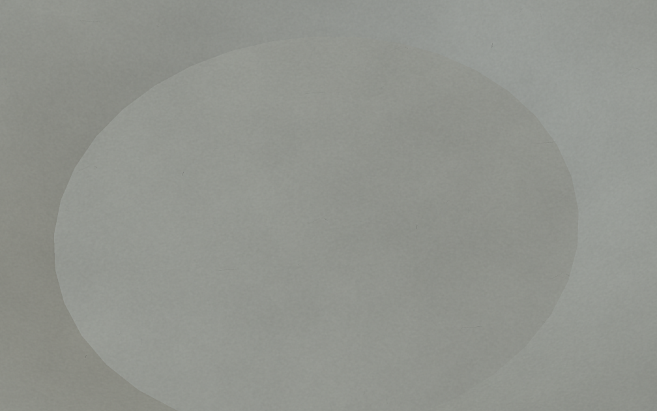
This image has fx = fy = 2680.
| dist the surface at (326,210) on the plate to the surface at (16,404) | 8 cm |
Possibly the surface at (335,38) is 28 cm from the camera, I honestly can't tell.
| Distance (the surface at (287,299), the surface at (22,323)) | 5 cm |
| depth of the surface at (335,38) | 60 cm |
